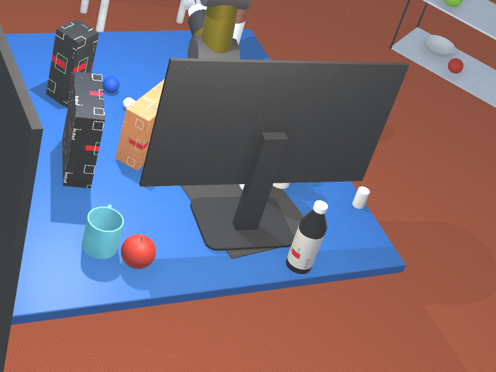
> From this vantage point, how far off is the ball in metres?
About 2.85 meters.
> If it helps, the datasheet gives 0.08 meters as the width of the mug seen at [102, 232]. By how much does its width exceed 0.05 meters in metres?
0.03 meters.
